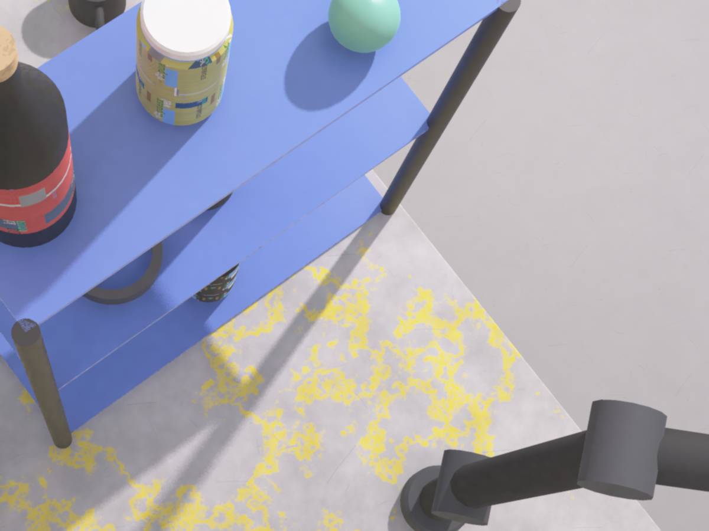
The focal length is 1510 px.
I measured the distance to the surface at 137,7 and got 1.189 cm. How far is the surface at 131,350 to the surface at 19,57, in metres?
~0.381 meters.

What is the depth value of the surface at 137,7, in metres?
About 1.189 meters, going by the photo. Is 1.189 cm a typo?

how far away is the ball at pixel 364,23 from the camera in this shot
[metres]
~1.157 meters.

